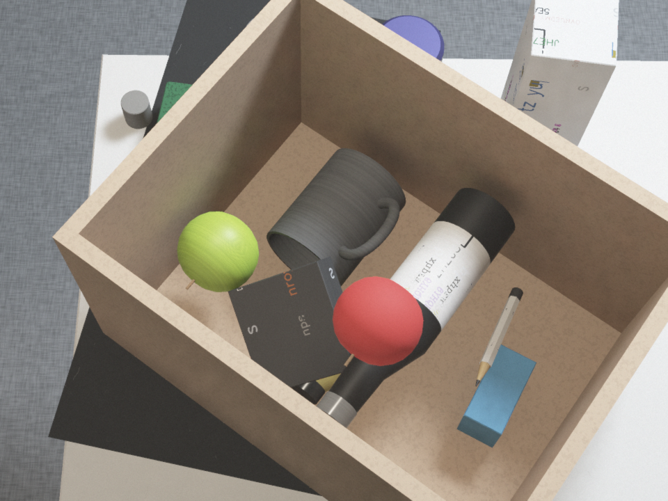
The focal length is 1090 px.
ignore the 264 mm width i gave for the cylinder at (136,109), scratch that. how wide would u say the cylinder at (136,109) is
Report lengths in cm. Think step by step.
Depth ≈ 106.7 cm
Edges: (123, 113), (149, 105)
Size in pixels = sqrt((149 - 123)^2 + (113 - 105)^2) = 27 px
True size = depth * size in pixels / focal length = 106.7 * 27 / 1090 = 2.6 cm
